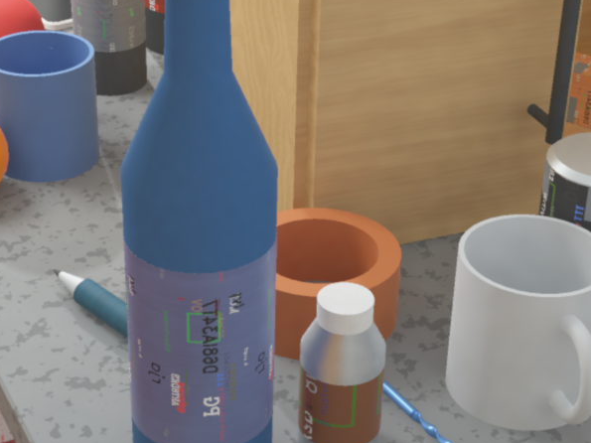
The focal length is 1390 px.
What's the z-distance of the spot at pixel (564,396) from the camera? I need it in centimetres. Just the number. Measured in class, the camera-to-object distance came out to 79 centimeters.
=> 79
